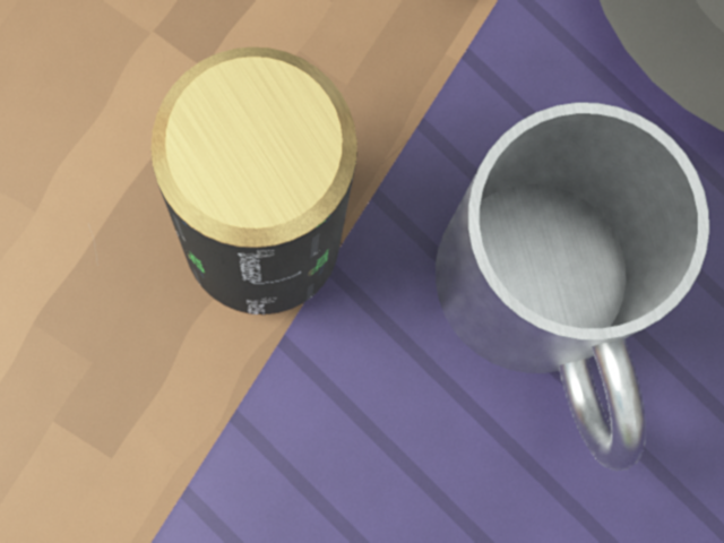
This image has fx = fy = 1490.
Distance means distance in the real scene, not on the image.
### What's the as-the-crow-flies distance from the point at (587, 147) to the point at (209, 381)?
5.8 inches.

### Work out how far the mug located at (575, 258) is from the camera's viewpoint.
20.2 inches.

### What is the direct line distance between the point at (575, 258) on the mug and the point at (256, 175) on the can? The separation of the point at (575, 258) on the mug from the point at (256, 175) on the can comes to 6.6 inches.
6.6 inches.

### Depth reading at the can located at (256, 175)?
14.8 inches.

